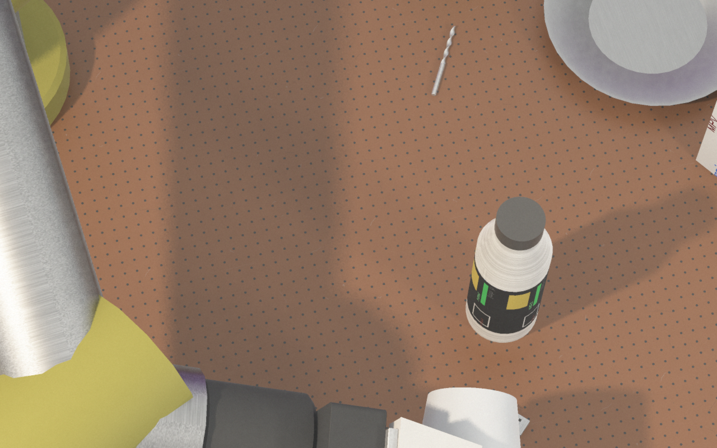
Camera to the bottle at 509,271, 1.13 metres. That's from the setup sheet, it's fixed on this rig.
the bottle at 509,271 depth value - 1.13 metres
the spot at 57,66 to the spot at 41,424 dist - 0.29 metres
